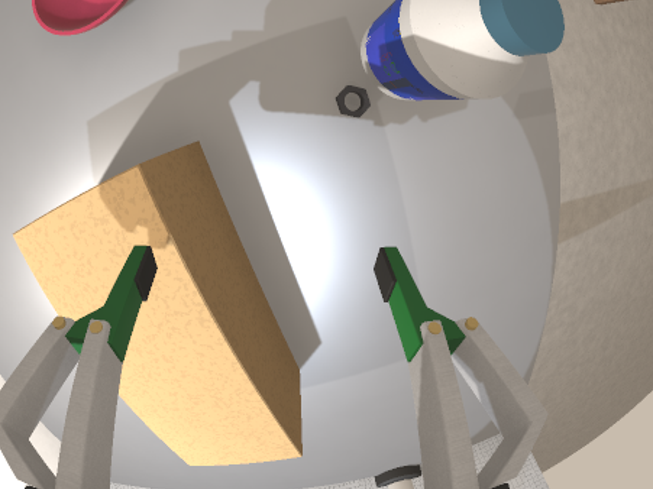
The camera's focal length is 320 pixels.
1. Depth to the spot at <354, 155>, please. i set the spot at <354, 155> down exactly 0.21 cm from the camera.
About 0.21 metres, going by the photo. Is 0.21 cm a typo?
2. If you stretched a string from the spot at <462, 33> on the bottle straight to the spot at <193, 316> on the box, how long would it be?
Somewhere around 0.164 metres.
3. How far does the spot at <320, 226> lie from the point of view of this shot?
Close to 0.228 metres.
